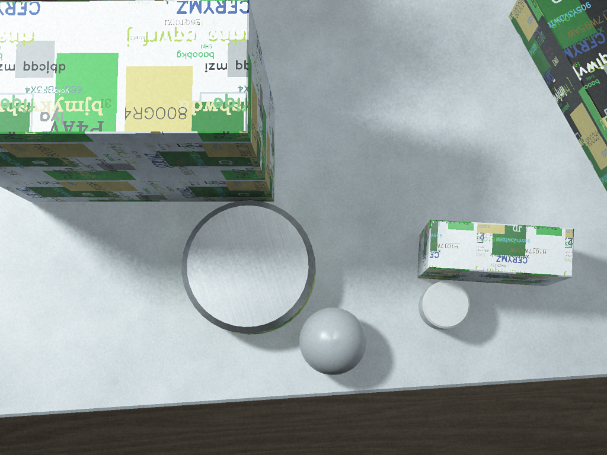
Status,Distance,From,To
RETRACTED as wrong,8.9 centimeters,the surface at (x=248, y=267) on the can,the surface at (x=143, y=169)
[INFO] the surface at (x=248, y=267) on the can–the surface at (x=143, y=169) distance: 10.5 centimeters
